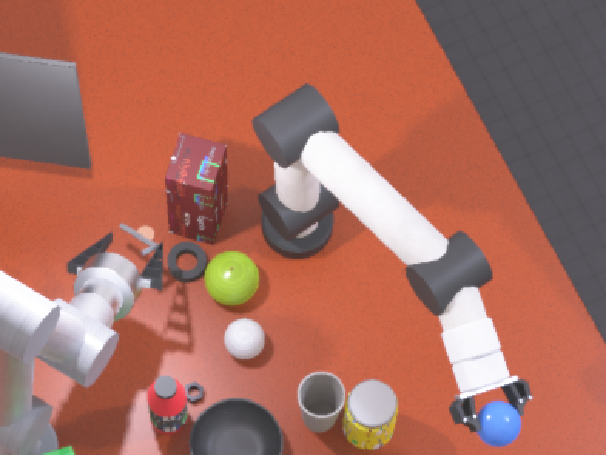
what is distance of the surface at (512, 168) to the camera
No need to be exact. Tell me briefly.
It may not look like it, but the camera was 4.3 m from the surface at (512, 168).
From what you told me, 4.3 m.
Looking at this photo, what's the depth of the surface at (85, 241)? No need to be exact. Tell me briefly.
3.5 m from the camera.
